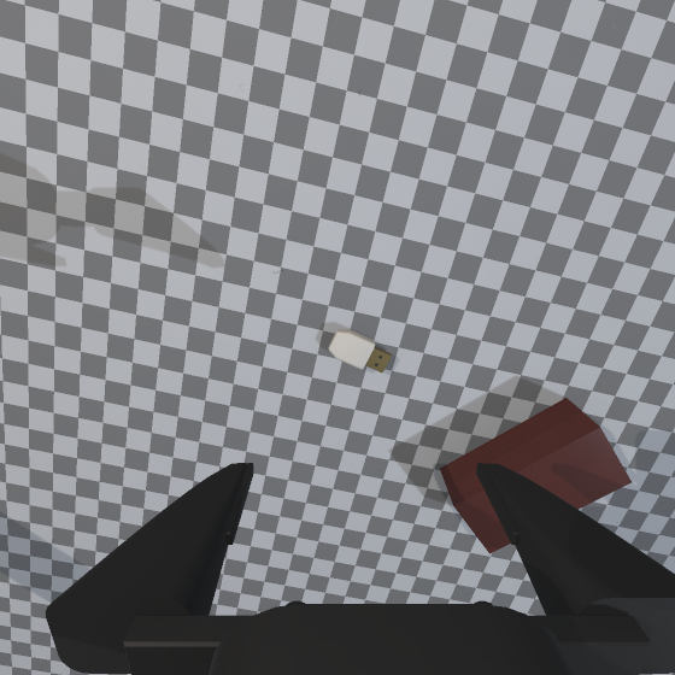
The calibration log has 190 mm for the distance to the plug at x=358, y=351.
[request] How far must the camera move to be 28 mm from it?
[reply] 162 mm
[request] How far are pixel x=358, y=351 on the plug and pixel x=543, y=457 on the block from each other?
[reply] ~96 mm
